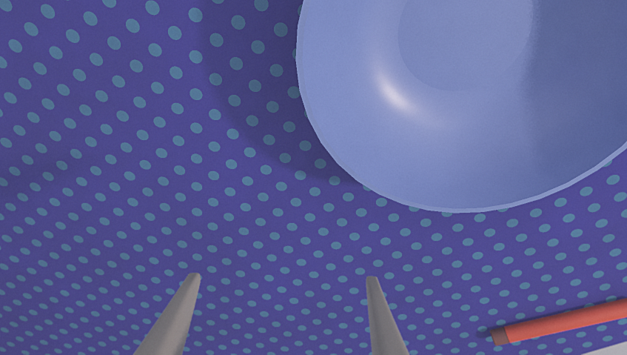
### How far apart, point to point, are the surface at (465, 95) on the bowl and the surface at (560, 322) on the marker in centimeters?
22.4 centimeters.

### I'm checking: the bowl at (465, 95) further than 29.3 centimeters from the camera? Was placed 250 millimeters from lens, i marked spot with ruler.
No.

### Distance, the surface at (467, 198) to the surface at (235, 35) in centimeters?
16 centimeters.

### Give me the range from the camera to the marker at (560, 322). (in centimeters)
35 centimeters.

